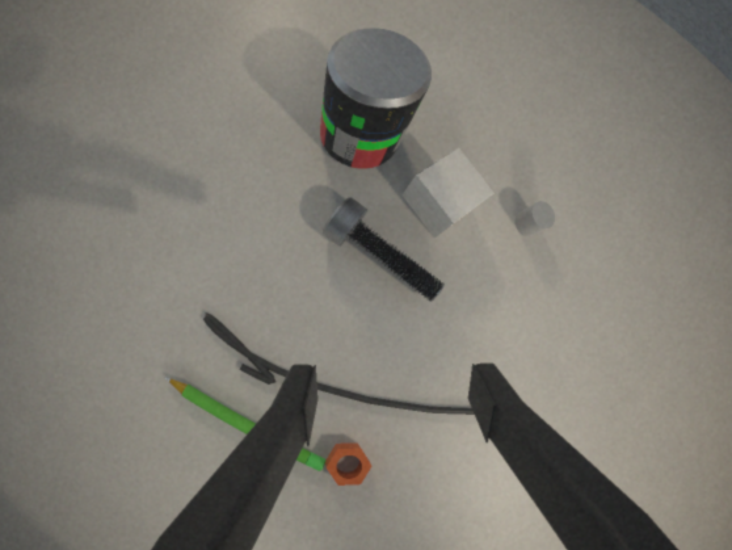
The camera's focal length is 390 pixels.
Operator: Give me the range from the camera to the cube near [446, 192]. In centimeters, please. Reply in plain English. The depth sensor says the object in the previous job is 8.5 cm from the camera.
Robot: The distance between the lens and the cube near [446, 192] is 30 cm.
